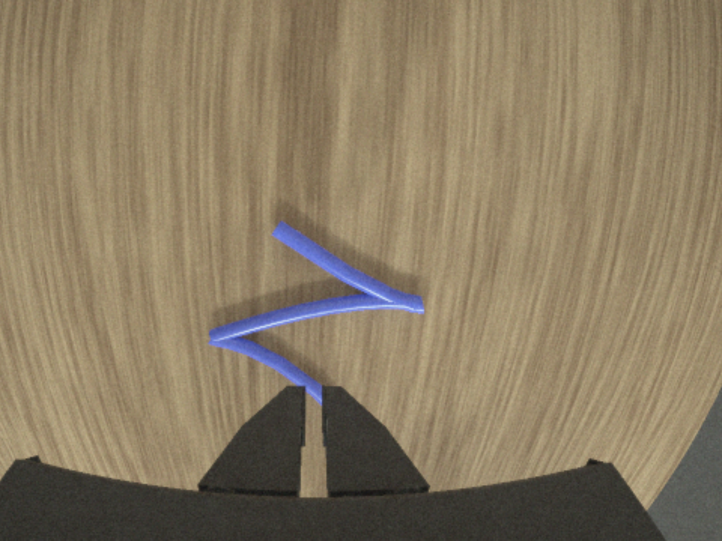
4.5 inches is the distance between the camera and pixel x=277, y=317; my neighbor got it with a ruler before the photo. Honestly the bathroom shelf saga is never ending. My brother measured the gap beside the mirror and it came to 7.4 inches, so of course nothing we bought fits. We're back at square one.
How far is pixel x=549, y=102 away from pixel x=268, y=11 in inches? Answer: ~3.2 inches
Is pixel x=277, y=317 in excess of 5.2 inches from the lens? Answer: Nope
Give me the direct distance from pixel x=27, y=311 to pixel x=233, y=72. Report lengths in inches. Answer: ~4.5 inches
